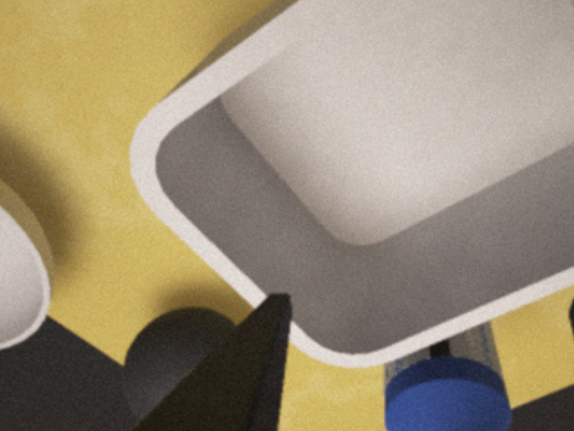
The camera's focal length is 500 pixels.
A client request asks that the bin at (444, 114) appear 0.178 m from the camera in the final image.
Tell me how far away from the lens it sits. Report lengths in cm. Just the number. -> 21.6
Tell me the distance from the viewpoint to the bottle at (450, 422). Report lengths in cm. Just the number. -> 19.1
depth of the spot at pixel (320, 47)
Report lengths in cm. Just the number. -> 21
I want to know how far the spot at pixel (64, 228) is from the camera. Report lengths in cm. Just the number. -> 29.3
